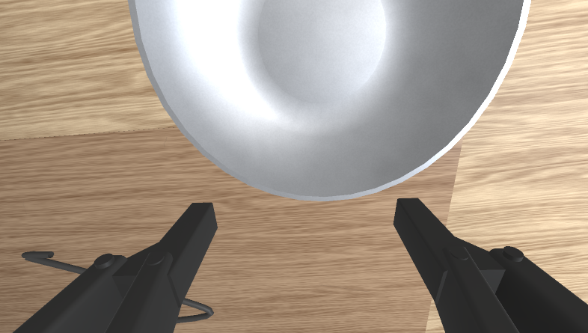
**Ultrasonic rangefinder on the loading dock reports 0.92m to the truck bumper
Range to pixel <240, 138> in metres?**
0.148m.

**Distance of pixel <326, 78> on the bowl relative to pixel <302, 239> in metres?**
0.124m.

